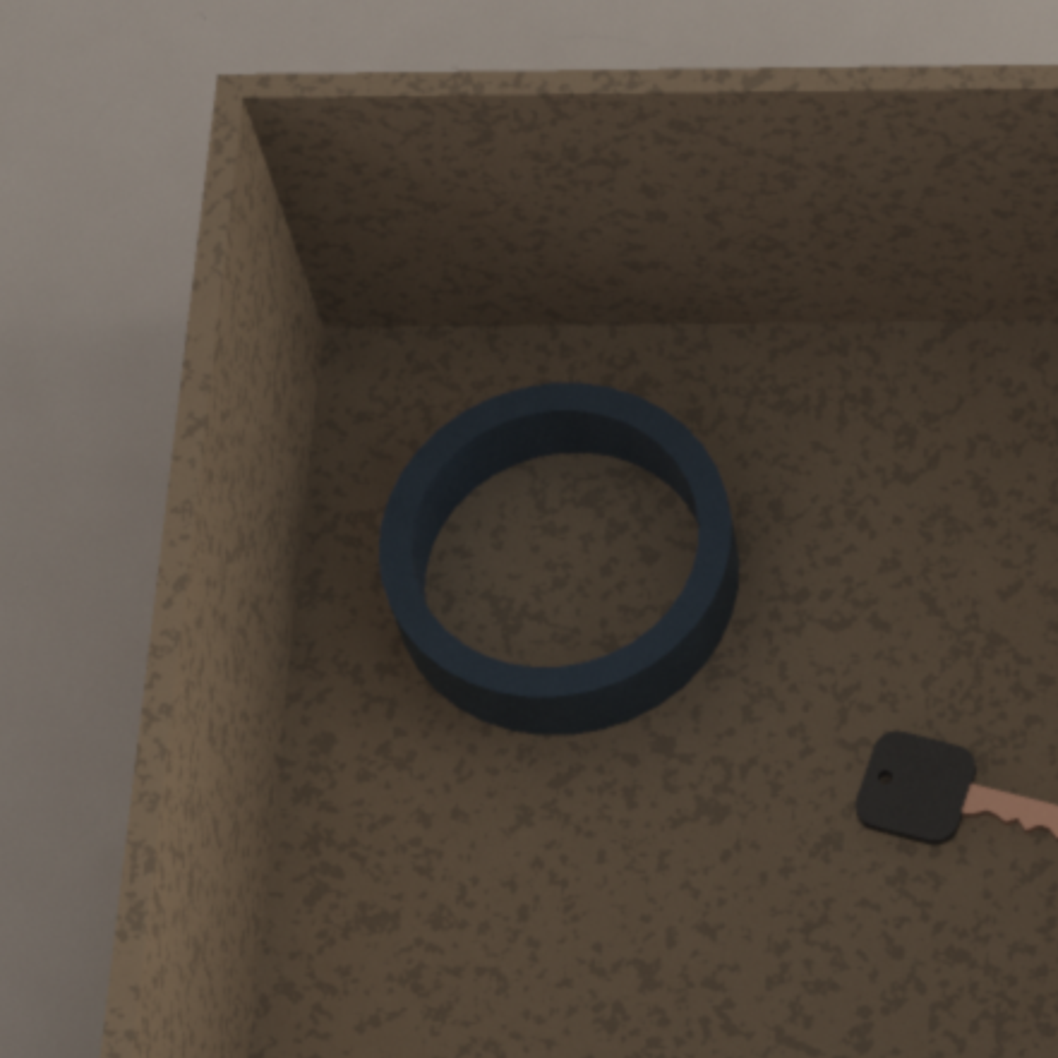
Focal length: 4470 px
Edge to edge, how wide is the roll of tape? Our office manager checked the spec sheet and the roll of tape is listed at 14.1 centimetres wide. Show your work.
Real size ~ 14.1 cm (given)
There's nothing to calculate: the width is 14.1 cm.
